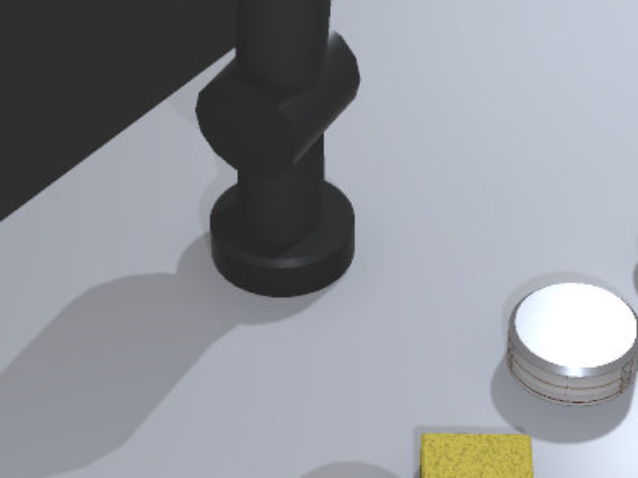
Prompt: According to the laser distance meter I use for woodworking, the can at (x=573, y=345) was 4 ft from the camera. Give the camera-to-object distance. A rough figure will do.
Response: 4 ft

